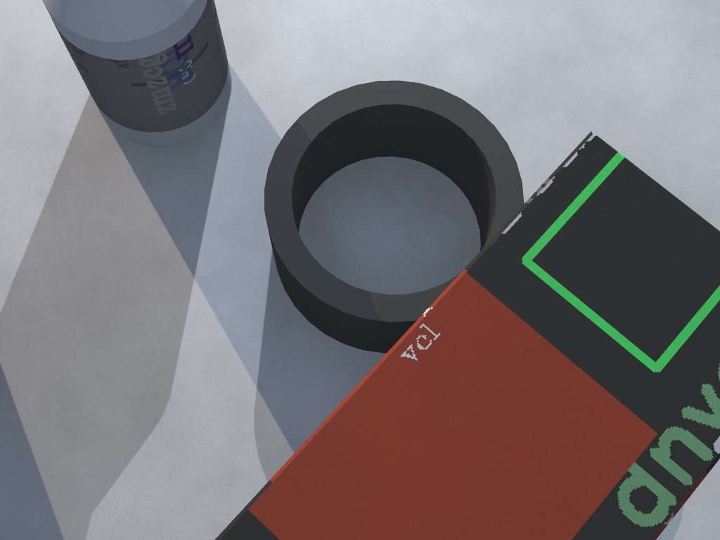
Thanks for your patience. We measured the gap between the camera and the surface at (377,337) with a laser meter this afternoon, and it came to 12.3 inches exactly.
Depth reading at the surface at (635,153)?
Approx. 13.9 inches.
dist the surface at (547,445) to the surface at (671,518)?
Approx. 0.8 inches.
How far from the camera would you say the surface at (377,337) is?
12.3 inches.
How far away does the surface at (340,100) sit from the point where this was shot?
Approx. 12.4 inches.
